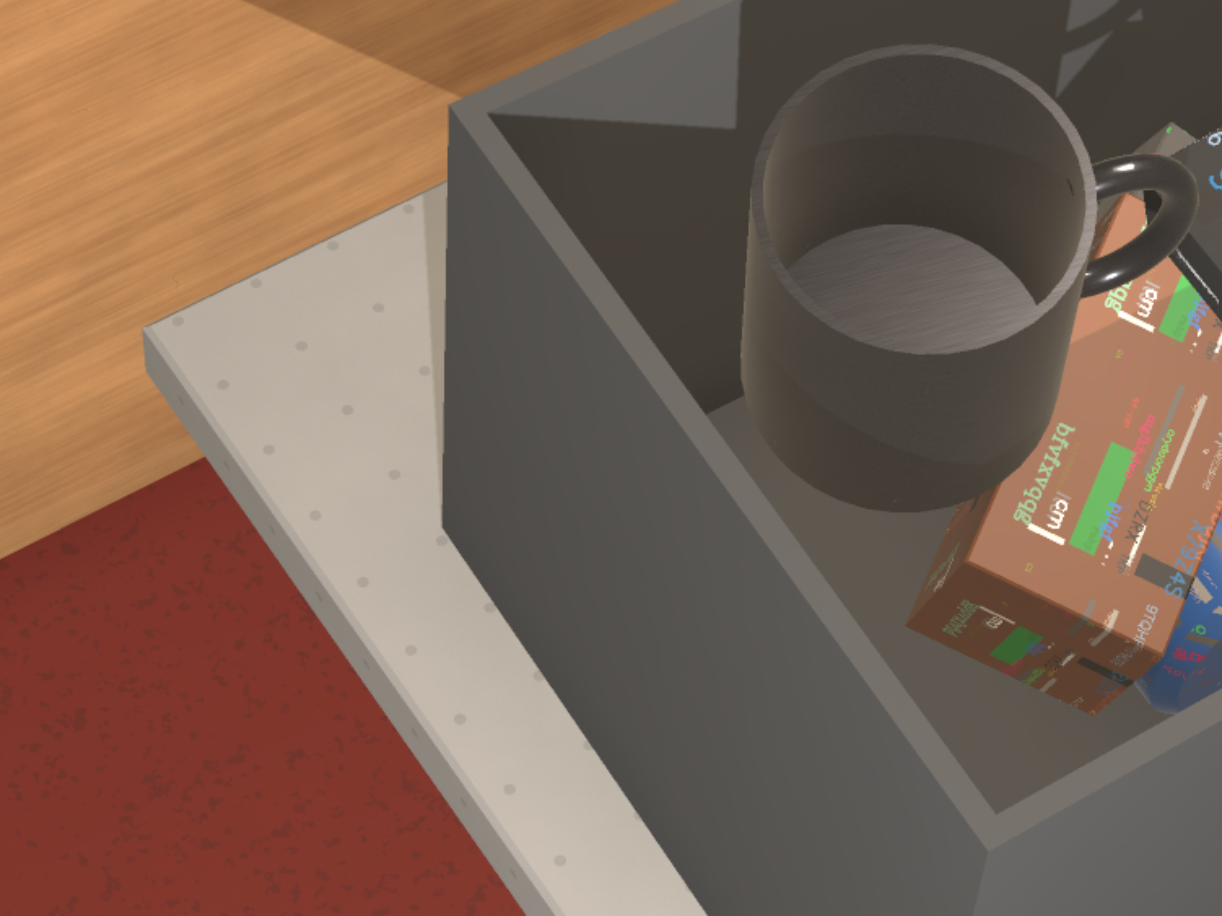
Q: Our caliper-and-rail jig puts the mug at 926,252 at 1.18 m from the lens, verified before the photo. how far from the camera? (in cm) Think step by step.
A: Distance = 118.0 cm, as given
No estimate is needed, so the answer is 118.0 cm.
